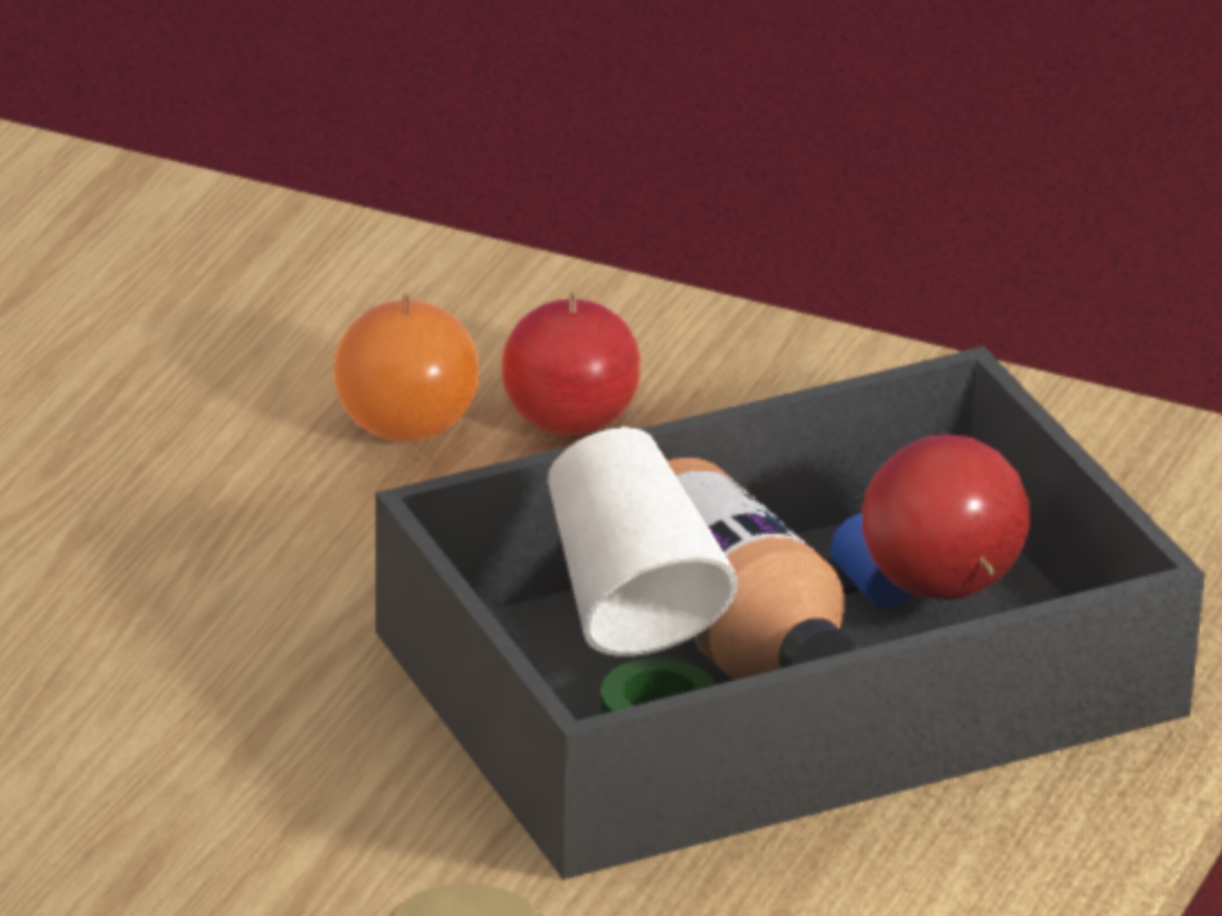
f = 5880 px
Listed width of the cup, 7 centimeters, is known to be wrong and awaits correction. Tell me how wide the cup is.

Roughly 6 centimeters

